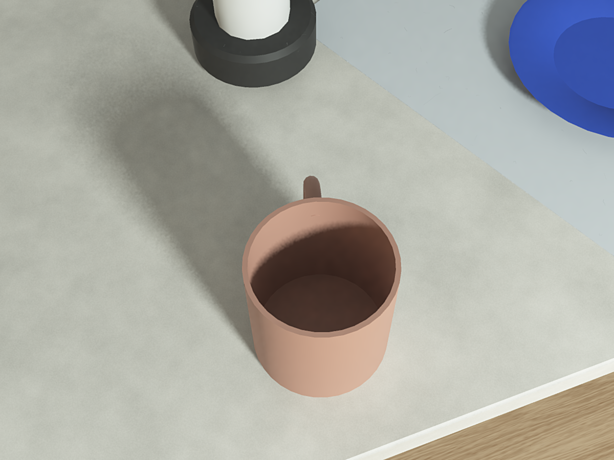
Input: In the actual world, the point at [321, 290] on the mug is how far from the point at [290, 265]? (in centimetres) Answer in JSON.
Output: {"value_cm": 3}
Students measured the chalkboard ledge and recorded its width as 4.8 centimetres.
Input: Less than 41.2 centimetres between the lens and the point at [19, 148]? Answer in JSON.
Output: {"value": false}
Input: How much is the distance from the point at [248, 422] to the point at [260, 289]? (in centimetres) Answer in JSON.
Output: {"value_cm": 8.2}
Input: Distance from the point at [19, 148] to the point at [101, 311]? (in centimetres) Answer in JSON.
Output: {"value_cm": 15.6}
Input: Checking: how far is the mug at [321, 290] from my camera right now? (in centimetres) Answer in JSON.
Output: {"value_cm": 53.2}
